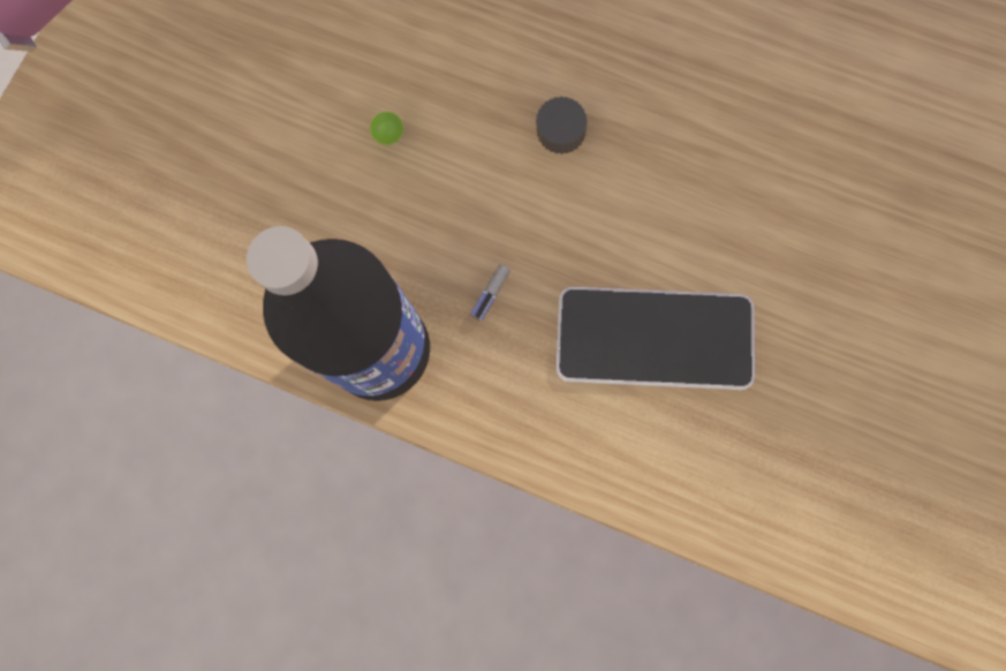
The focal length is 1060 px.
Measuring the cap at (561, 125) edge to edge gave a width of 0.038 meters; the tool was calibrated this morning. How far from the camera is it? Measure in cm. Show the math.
True size = 3.8 cm (your figure)
Edges: (536, 125), (585, 125)
Size in pixels = 585 - 536 = 49 px
Distance from the camera = focal length * true size / size in pixels = 1060 * 3.8 / 49 = 82.2 cm
